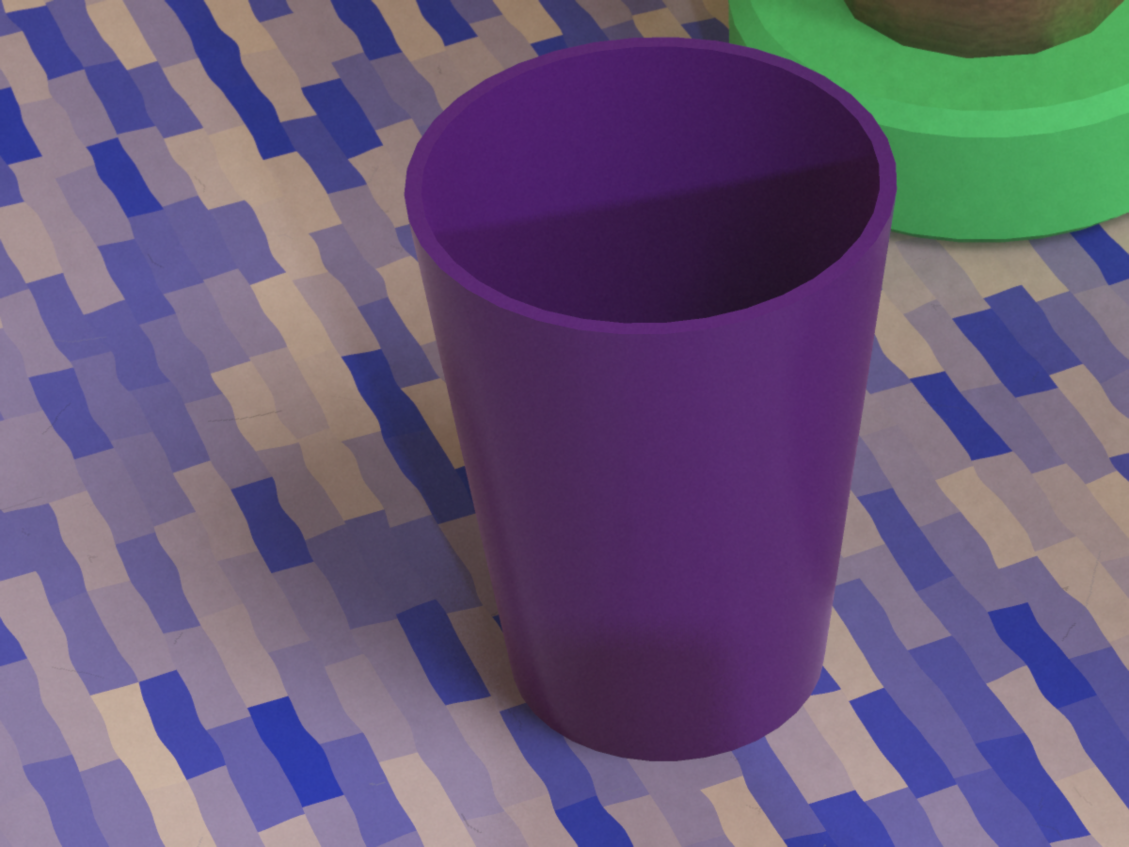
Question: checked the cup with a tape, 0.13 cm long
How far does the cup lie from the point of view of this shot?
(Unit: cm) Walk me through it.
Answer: 0.13 cm can't be right, so I'll go by the picture.
Physical span ≈ 13.4 cm
Edge pixels: (617, 39), (775, 729)
Span in the image = √((775 − 617)² + (729 − 39)²) = 708 px
Focal length ≈ 4270 px
Depth = focal length × physical span / span in the image = 4270 × 13.4 / 708 = 80.8 cm
